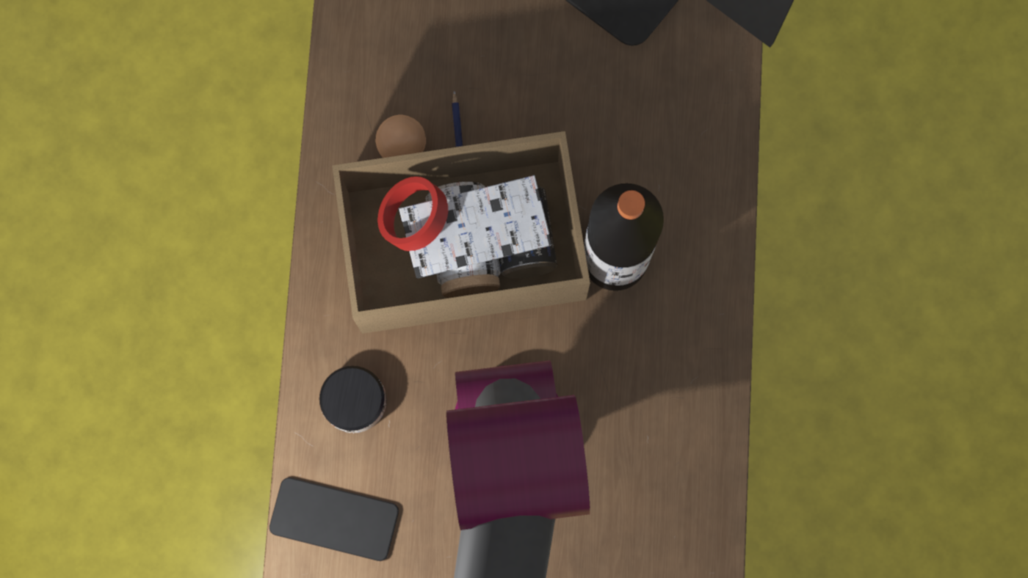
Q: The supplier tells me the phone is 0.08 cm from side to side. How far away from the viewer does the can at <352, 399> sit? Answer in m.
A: roughly 2.03 metres
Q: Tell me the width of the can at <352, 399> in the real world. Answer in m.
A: roughly 0.09 metres
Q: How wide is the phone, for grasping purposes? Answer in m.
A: Roughly 0.08 metres. The 0.08 cm figure must have the wrong number or unit.
